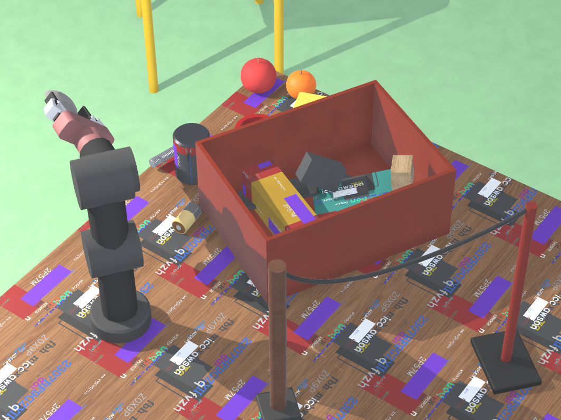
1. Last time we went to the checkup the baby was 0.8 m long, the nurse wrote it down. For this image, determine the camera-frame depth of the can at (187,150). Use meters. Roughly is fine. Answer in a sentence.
I'd say 2.8 m.
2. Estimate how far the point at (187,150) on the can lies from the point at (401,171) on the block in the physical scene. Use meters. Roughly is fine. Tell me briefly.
Looks like 0.4 m.
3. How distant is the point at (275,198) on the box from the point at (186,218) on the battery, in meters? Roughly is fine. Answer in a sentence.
The distance is about 0.2 m.
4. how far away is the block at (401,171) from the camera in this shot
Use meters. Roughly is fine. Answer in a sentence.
It's roughly 2.7 m from the lens.
